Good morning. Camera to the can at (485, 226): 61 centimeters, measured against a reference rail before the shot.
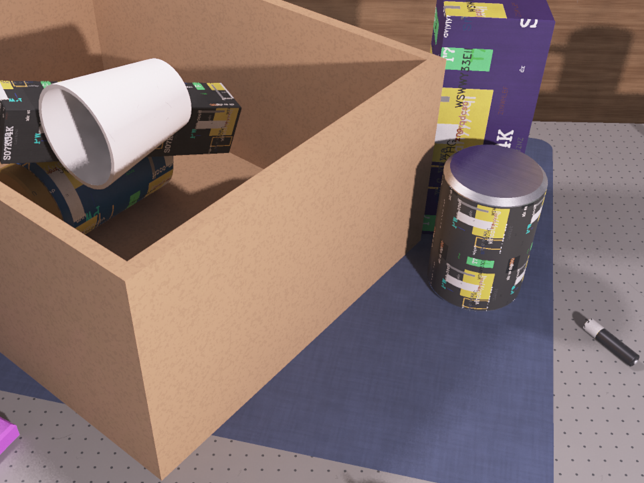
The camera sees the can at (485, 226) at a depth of 61 centimeters.
